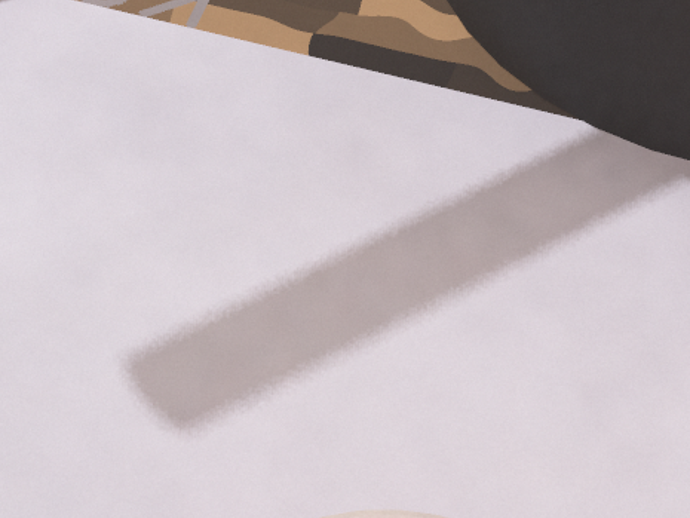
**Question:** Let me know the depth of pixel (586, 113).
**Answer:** Roughly 50.3 centimeters

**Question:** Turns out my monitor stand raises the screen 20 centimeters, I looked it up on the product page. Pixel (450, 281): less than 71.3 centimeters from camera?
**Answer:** Yes

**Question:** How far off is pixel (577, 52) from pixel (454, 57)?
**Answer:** Roughly 4.3 centimeters

